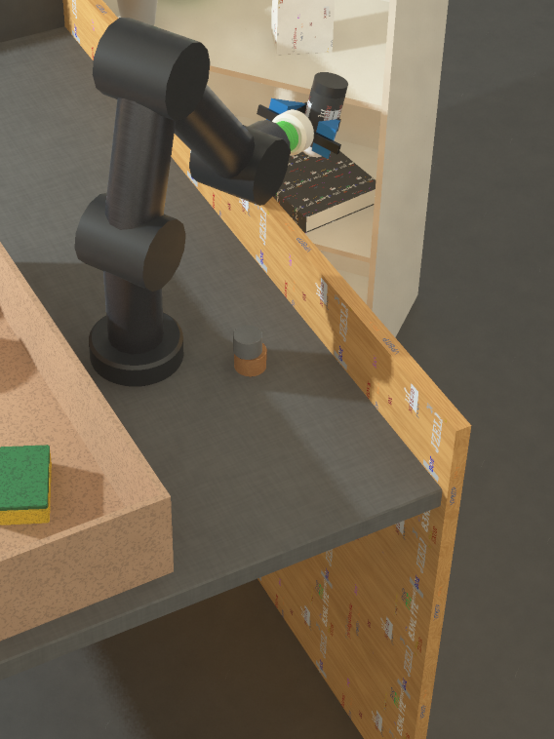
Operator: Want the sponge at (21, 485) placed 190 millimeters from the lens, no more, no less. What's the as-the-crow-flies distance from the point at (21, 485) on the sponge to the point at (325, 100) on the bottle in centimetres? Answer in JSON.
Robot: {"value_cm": 71}
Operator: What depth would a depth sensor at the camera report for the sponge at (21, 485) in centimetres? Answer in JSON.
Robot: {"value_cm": 177}
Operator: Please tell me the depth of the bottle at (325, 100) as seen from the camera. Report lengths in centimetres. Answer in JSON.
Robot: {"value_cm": 215}
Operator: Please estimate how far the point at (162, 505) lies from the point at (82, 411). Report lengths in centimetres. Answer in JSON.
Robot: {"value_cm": 23}
